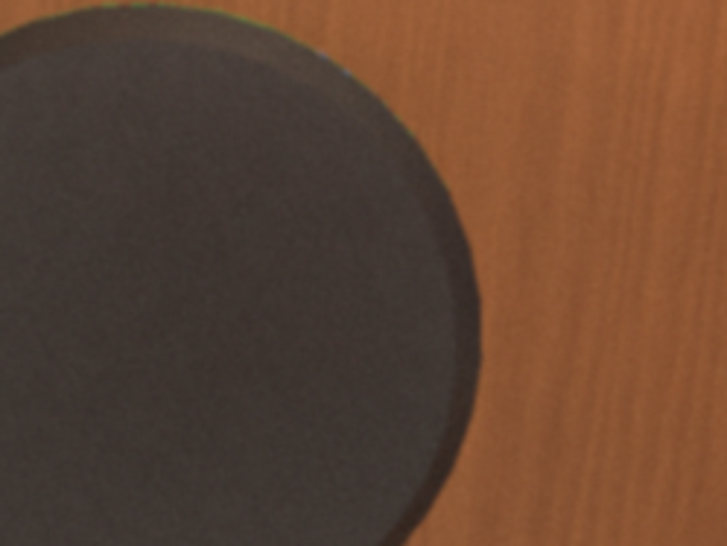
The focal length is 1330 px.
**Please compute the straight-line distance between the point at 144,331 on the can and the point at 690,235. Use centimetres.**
8.6 centimetres

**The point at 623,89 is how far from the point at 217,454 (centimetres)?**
8.1 centimetres

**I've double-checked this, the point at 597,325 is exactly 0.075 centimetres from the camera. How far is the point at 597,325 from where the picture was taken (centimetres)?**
It looks closer to 20.3 centimetres, so I'd double-check that 0.075 centimetres.

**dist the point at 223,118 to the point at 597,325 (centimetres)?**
7.4 centimetres

